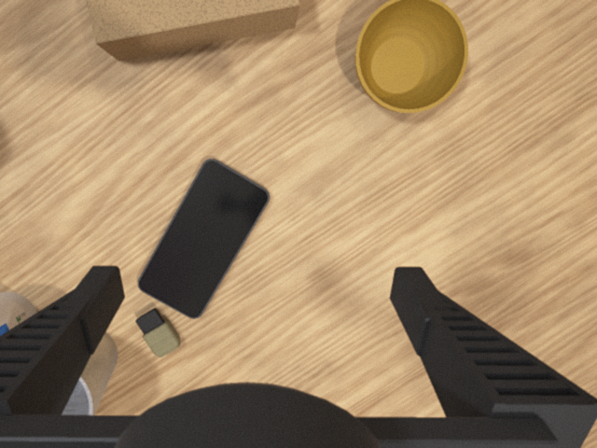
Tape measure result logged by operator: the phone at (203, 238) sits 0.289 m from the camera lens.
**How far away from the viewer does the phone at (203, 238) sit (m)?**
0.289

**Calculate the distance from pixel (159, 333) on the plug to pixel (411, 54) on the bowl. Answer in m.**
0.29

